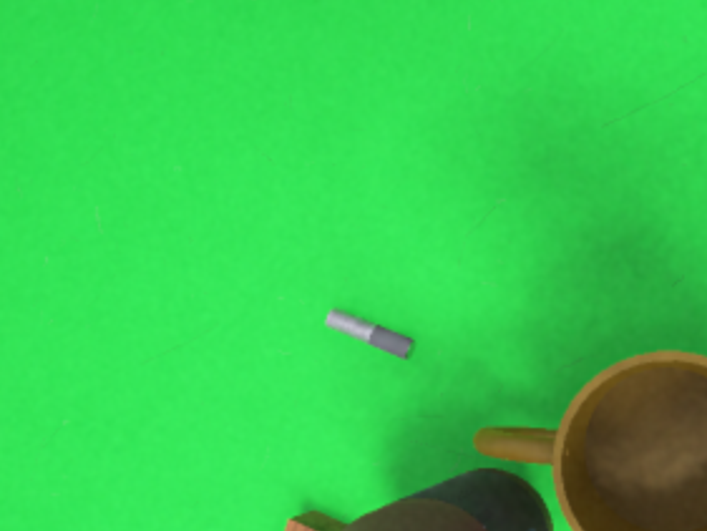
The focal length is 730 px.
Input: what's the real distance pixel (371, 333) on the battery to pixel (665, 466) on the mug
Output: Close to 14.7cm.
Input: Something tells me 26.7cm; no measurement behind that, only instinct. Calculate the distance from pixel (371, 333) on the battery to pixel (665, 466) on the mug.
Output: That's roughly 14.7cm.
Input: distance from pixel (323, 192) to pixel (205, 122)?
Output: ~7.9cm
